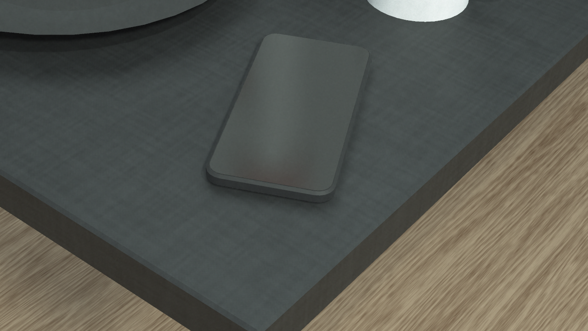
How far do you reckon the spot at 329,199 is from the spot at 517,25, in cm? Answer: 23
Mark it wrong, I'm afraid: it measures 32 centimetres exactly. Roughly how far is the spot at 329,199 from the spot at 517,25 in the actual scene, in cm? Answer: 32
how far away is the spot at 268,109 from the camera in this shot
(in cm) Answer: 87.5
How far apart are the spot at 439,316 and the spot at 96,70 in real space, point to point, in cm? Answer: 121.8
